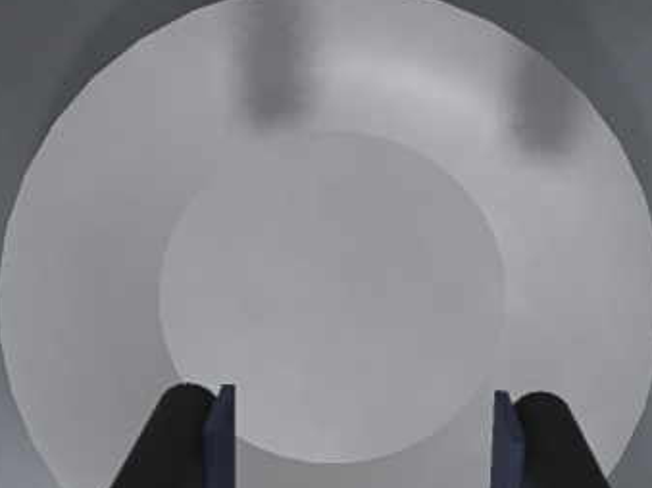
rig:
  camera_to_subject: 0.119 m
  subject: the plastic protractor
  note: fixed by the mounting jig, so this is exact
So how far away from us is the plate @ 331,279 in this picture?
0.196 m
